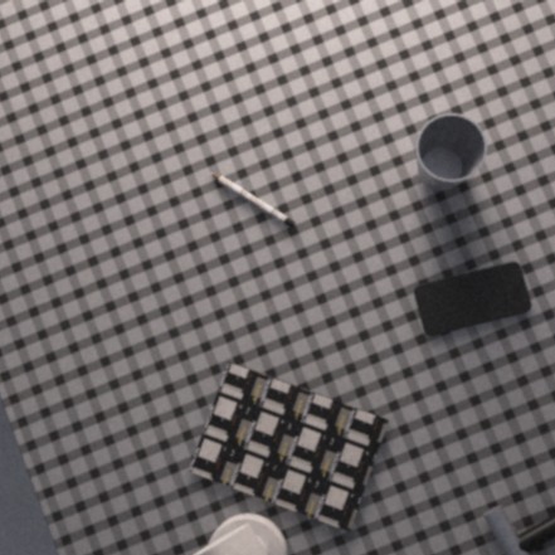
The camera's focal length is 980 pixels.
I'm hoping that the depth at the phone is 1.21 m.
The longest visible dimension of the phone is 0.14 m.
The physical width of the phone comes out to 0.07 m.
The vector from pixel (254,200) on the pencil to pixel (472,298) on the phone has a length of 0.32 m.
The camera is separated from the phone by 1.3 m.
